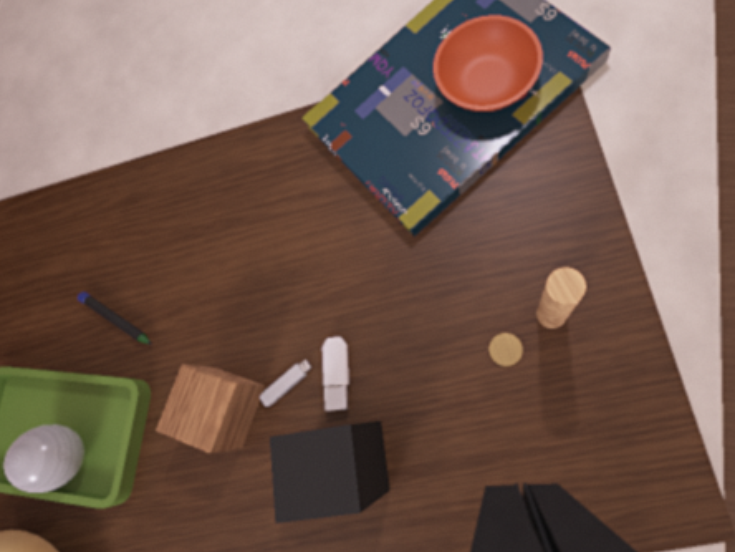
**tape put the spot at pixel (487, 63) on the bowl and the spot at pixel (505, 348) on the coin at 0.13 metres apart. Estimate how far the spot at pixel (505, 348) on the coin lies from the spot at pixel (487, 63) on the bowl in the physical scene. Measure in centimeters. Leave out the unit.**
13

